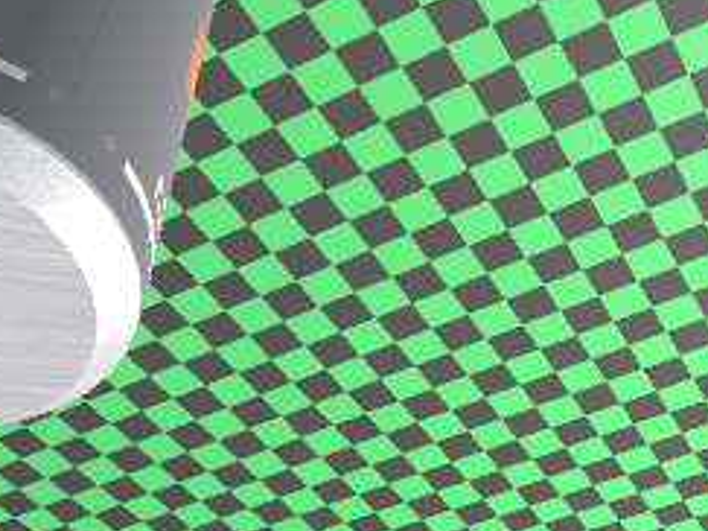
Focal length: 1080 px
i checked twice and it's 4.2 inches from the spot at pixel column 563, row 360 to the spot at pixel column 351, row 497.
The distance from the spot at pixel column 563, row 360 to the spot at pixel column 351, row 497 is 4.2 inches.
